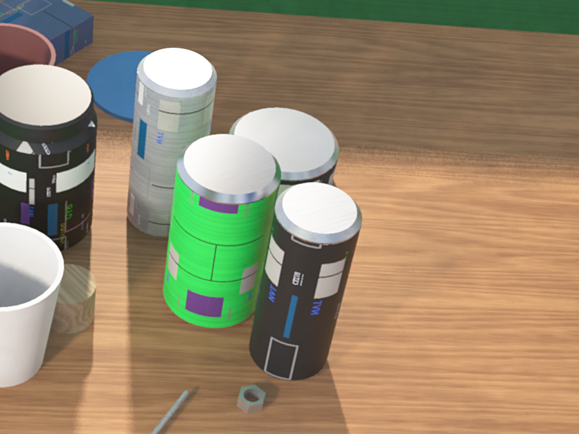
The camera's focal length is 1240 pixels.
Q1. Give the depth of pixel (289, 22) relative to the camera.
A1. The camera is 1128 mm from pixel (289, 22).

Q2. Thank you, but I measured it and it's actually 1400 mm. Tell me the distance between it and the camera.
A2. Based on your figure, 1400 mm.

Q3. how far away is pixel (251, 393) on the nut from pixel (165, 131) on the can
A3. I get 227 mm.

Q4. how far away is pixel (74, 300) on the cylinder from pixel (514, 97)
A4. 584 mm

